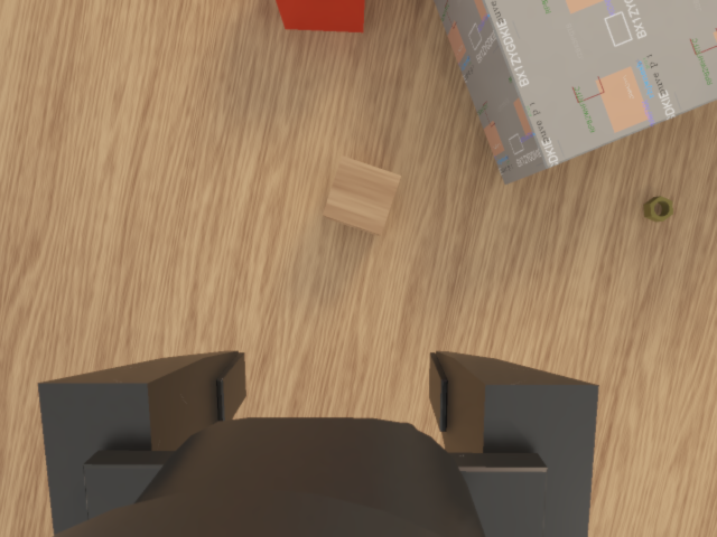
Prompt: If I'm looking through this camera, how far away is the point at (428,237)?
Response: approximately 27.3 cm

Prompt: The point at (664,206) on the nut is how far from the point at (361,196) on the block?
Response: approximately 18 cm

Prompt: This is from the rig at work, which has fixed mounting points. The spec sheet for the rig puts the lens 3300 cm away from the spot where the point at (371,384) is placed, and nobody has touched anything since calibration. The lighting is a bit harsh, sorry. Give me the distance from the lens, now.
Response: I think there's been a mix-up: it looks like 27.8 cm, not 3300 cm.

